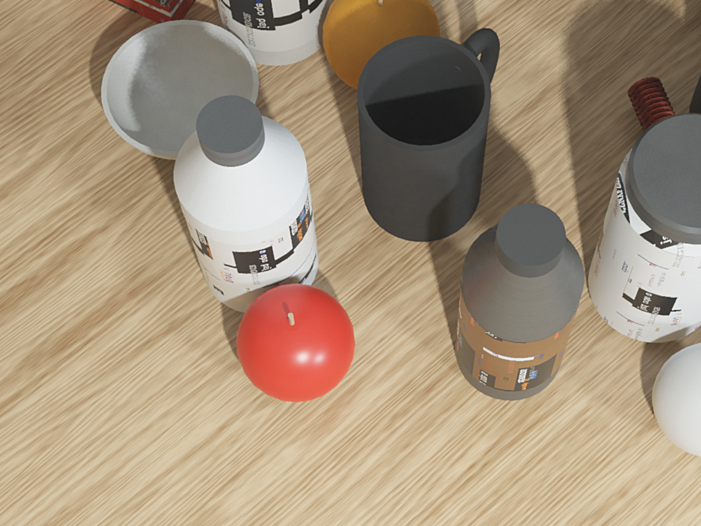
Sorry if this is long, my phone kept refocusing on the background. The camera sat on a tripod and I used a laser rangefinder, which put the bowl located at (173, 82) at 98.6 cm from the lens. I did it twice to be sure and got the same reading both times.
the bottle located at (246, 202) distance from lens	79.2 cm
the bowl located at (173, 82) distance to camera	98.6 cm
